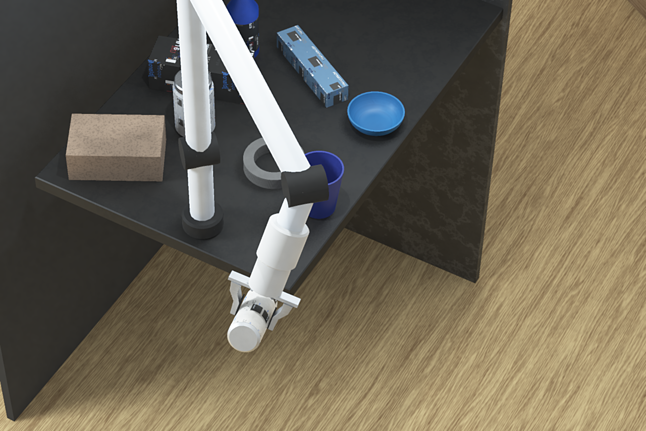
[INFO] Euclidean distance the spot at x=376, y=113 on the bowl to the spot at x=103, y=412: 1.04m
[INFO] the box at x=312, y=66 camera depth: 3.49m
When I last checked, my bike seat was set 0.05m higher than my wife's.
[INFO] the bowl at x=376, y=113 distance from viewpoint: 3.45m
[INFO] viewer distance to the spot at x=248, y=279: 2.85m
